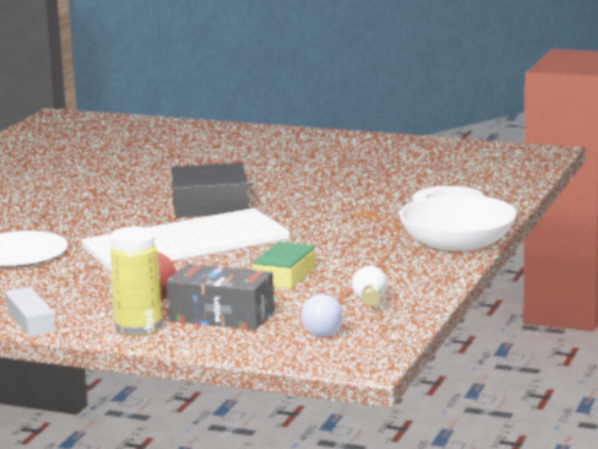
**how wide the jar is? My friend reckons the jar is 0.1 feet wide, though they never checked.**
0.2 feet.

